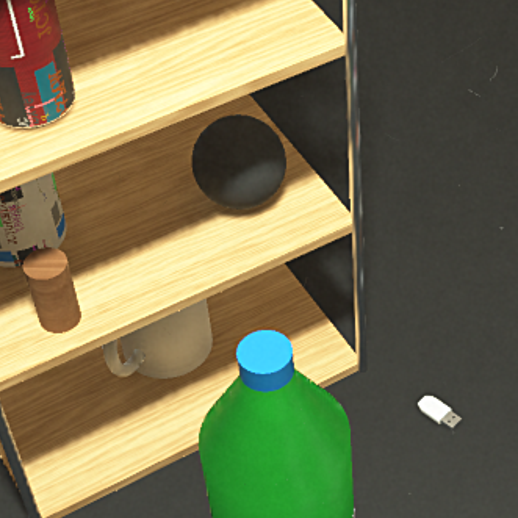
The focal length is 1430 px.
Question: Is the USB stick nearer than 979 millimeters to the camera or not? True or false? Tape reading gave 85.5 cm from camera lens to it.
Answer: True.

